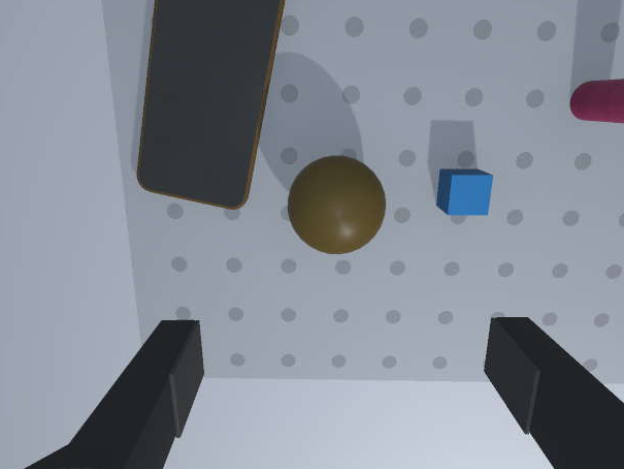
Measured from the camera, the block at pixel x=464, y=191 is 250 mm away.
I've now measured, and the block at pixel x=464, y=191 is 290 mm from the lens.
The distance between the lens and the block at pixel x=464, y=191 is 290 mm.
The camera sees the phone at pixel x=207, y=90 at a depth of 287 mm.
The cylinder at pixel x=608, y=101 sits 261 mm from the camera.
